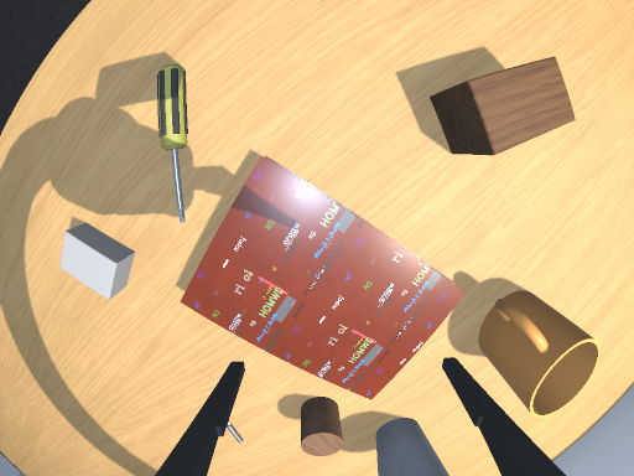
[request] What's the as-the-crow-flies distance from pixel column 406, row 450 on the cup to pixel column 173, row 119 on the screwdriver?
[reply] 34.5 cm
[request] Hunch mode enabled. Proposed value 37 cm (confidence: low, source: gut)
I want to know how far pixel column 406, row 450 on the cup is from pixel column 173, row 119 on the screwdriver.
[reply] 34.5 cm
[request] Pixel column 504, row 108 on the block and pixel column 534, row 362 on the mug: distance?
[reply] 18.3 cm
